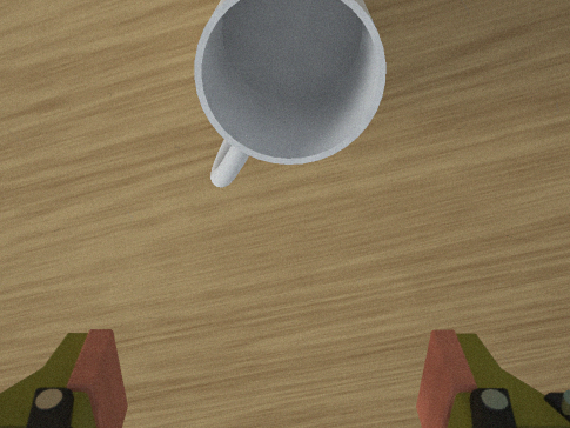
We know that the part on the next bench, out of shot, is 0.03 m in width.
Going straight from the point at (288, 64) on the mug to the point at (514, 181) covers 0.155 m.
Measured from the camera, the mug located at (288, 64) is 0.298 m away.
